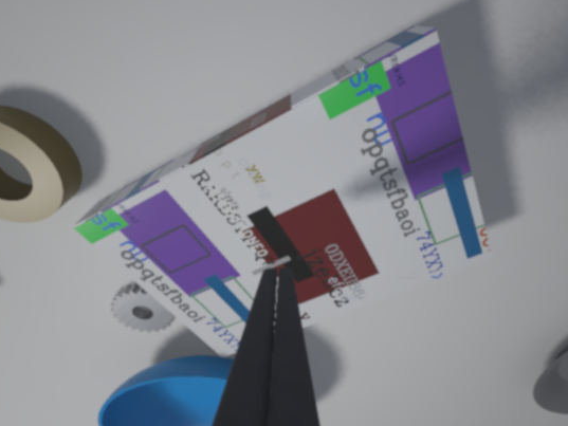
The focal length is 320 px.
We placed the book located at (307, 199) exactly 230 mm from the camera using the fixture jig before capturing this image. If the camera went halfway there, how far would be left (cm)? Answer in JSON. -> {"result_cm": 11.5}
